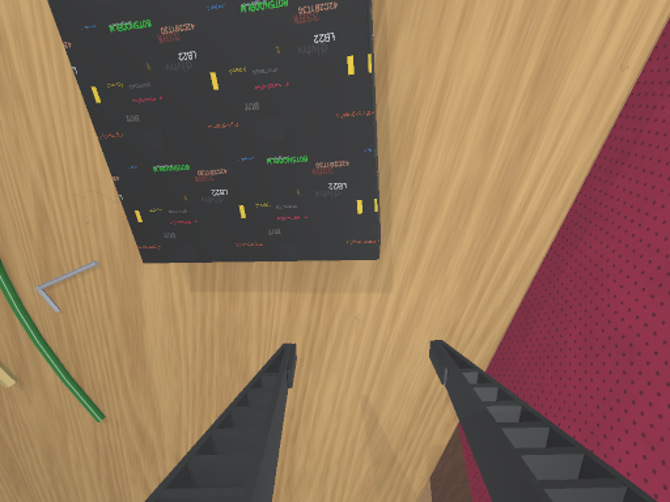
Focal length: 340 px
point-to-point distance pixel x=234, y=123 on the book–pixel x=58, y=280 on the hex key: 17.3 cm
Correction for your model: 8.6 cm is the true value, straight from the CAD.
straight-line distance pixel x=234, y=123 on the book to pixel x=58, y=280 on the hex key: 8.6 cm
